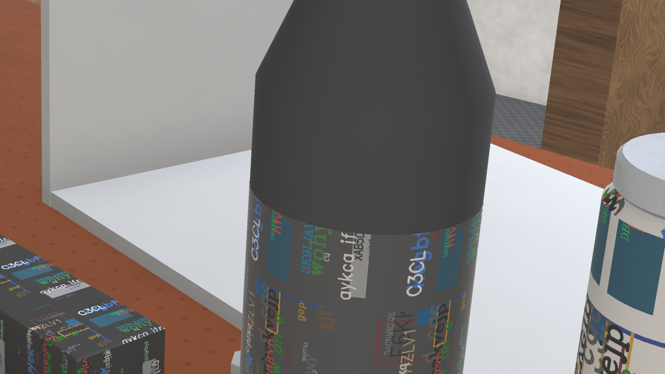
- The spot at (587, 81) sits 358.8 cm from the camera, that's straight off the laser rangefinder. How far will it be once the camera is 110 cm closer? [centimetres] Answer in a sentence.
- It works out to 248.8 cm.
